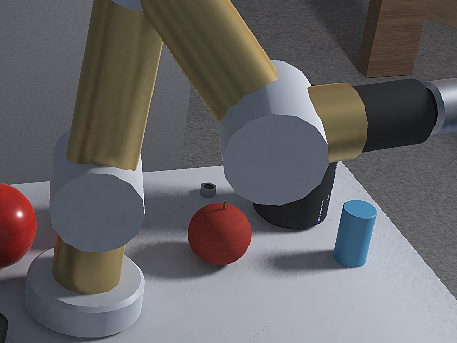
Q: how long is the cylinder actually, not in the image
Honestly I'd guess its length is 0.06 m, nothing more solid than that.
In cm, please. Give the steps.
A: Distance: about 153.8 cm
Endpoints: (347, 266), (361, 201)
Apparent size = sqrt((361 - 347)^2 + (266 - 201)^2) = 66 px
Focal length: about 1560 px
Actual size = distance * apparent size / focal length = 153.8 * 66 / 1560 = 6.5 cm
